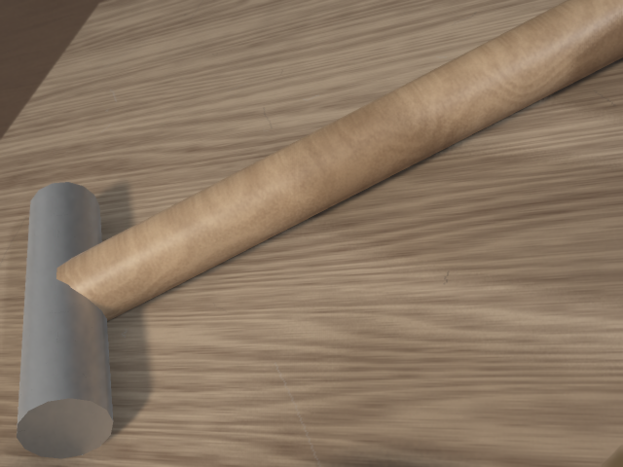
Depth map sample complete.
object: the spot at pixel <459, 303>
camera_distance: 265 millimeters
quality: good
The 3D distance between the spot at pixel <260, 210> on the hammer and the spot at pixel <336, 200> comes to 32 millimeters.
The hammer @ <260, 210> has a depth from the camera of 307 millimeters.
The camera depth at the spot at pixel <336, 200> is 315 millimeters.
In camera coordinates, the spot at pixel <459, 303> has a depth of 265 millimeters.
